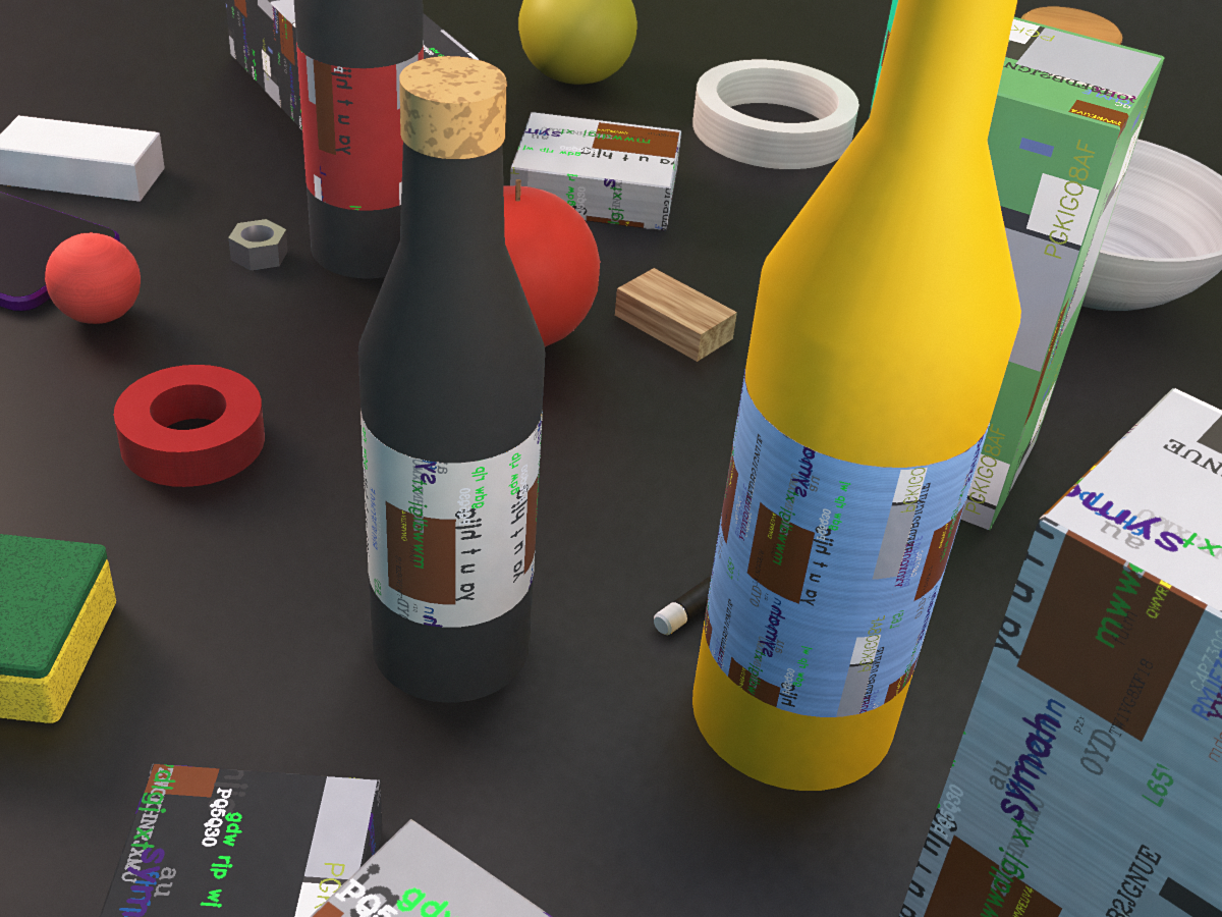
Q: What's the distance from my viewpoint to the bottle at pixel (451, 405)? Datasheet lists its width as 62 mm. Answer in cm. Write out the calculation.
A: Physical size = 6.2 cm (given)
Opposite edges: (359, 379), (543, 379)
Apparent size = 543 - 359 = 184 px
Focal length ≈ 1440 px
Depth = focal length × physical size / apparent size = 1440 × 6.2 / 184 = 48.5 cm
